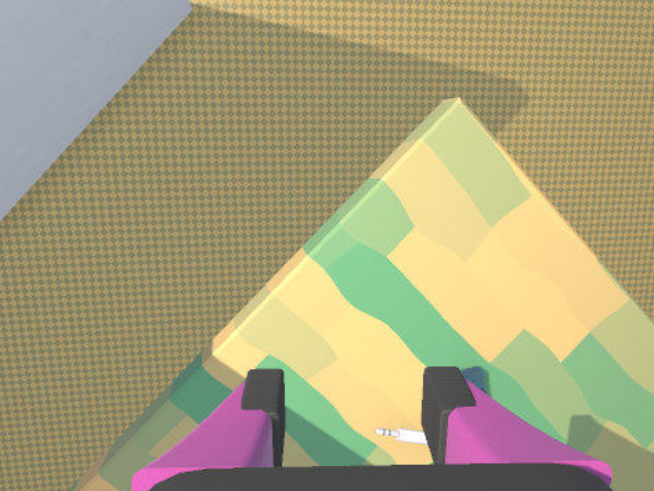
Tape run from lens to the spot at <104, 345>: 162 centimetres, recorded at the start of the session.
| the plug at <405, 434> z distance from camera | 46 centimetres. |
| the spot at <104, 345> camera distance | 162 centimetres. |
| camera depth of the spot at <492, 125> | 167 centimetres. |
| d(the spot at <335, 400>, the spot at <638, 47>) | 168 centimetres. |
